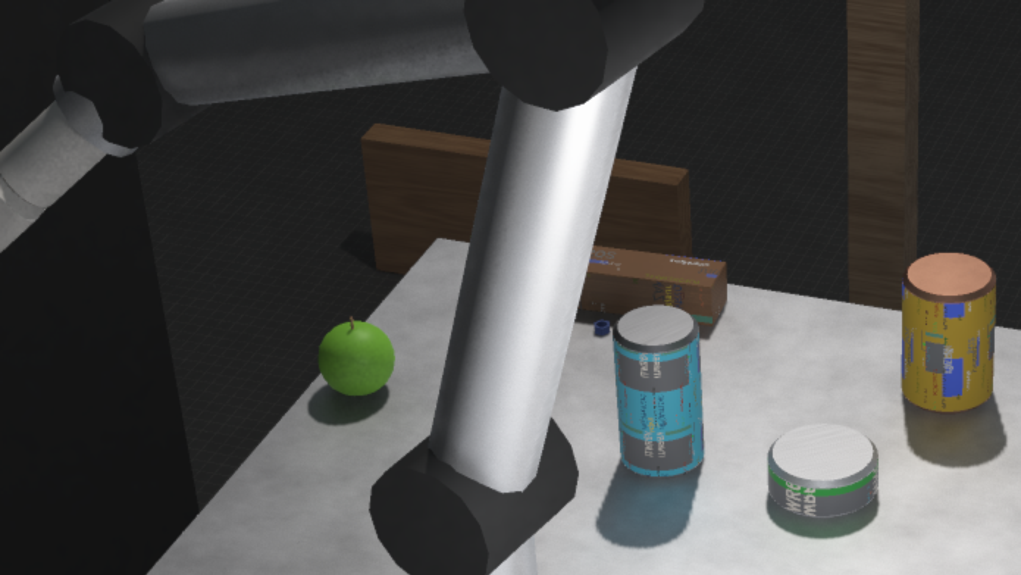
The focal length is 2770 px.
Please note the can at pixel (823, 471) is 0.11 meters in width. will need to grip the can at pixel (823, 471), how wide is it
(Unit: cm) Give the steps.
Physical size ≈ 11.0 cm (your figure)
There's nothing to calculate: the width is 11.0 cm.
